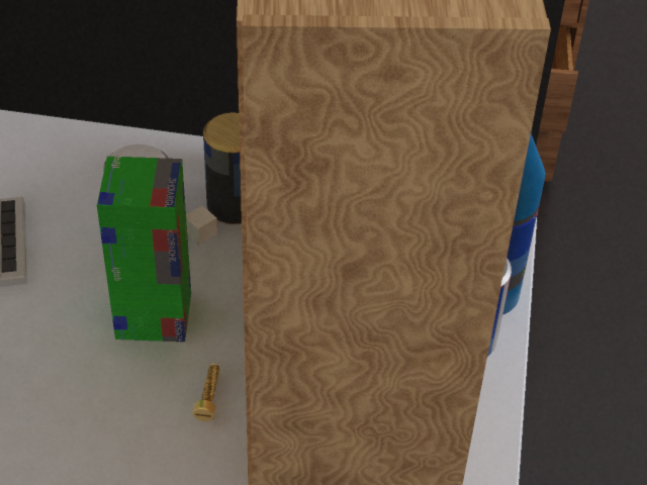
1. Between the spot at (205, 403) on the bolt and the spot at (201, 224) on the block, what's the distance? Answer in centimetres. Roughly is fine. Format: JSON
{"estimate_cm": 25}
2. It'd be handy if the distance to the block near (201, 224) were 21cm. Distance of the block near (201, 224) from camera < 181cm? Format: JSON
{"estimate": true}
